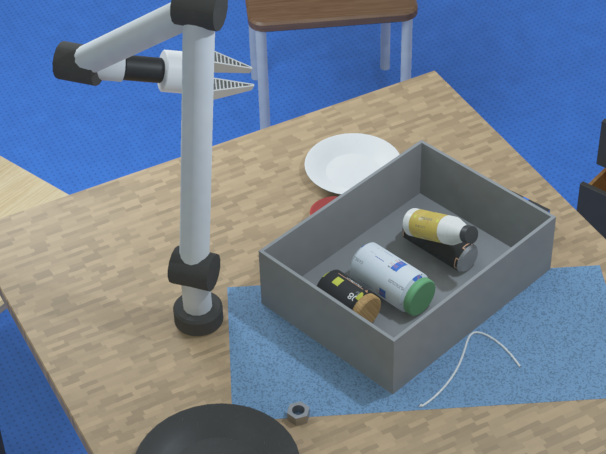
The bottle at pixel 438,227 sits 8.7 ft from the camera.
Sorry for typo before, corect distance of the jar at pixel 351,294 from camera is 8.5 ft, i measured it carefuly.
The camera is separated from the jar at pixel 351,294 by 8.5 ft.
